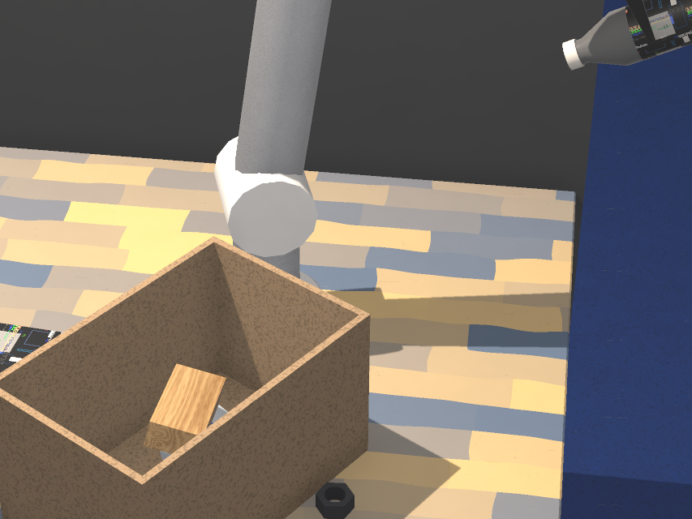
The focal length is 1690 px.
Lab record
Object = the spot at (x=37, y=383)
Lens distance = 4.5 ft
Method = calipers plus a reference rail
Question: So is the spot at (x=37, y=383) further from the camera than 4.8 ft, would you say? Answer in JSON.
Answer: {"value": false}

